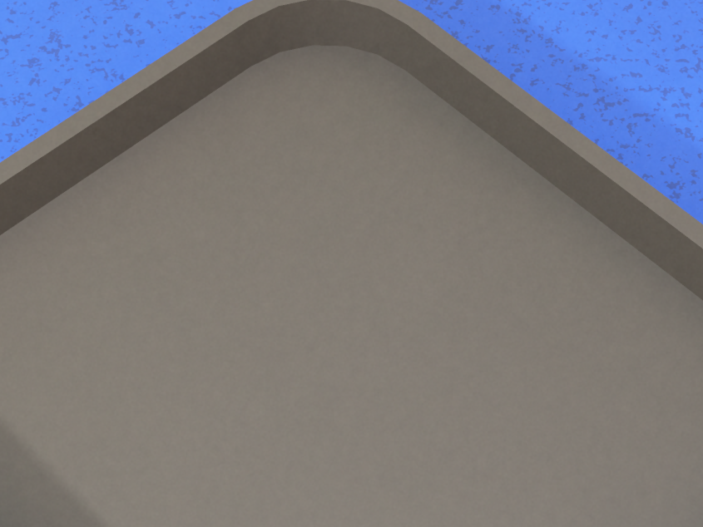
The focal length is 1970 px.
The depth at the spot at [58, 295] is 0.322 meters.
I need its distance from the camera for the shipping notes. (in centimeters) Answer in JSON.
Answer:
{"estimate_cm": 32.2}
